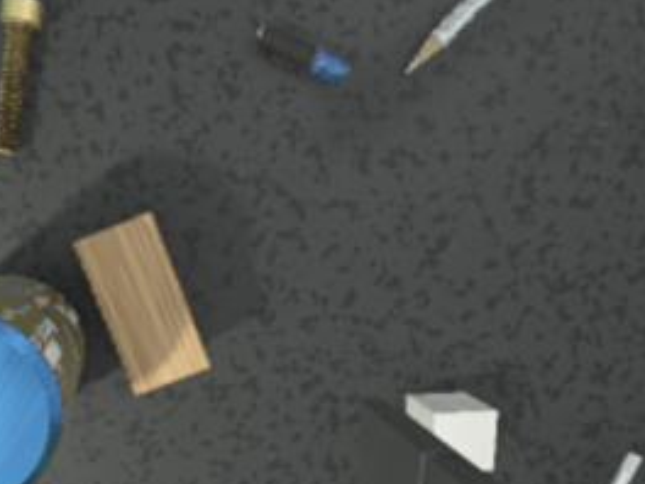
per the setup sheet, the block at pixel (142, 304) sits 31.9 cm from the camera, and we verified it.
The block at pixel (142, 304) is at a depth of 31.9 cm.
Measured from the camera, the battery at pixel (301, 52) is 38.1 cm away.
